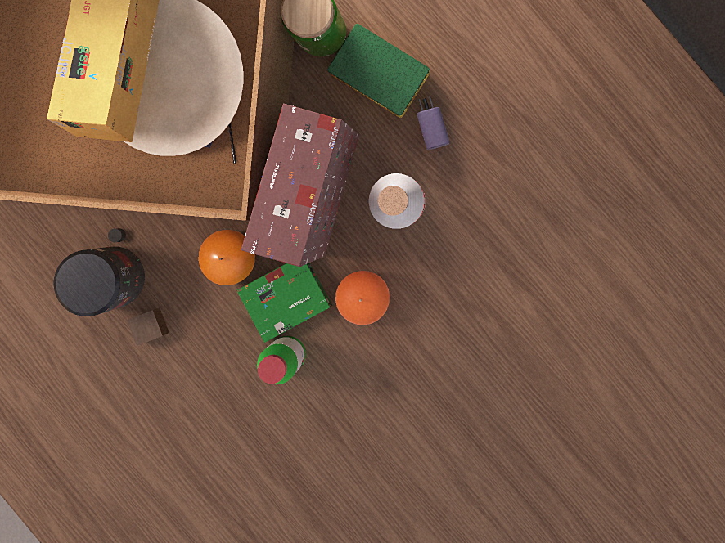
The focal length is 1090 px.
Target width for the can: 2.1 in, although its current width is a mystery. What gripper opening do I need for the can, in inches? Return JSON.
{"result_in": 2.8}
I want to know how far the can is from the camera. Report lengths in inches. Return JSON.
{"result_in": 47.5}
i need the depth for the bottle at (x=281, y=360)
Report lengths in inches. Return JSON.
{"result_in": 46.8}
